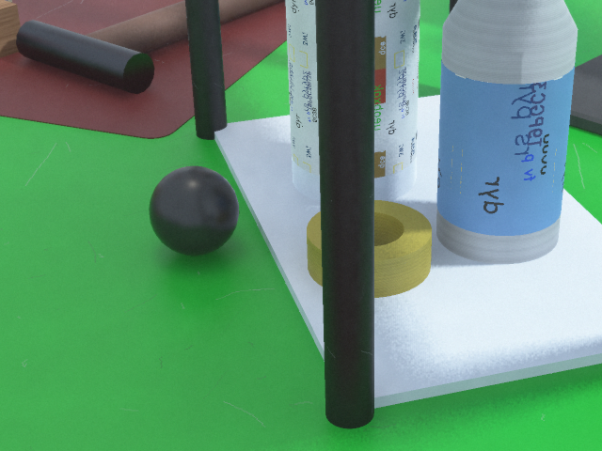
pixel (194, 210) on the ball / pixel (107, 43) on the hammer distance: 10 inches
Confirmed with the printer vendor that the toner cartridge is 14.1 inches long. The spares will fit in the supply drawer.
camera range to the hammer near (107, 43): 28.6 inches
